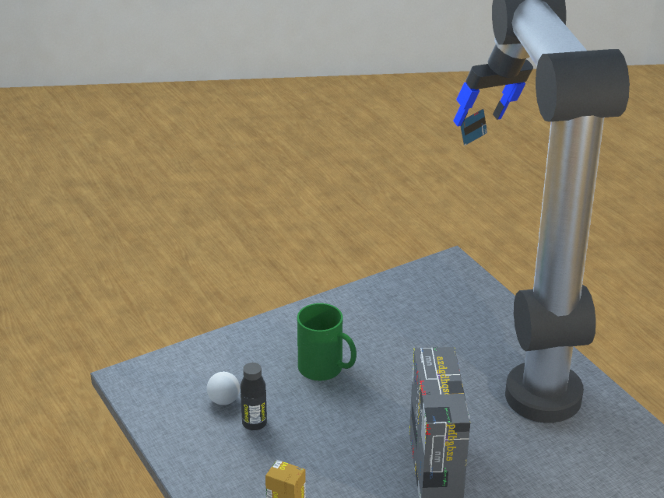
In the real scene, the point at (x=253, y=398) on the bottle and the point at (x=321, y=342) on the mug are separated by 0.17 m, point to point.
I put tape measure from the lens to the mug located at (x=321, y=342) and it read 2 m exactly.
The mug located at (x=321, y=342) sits 2 m from the camera.
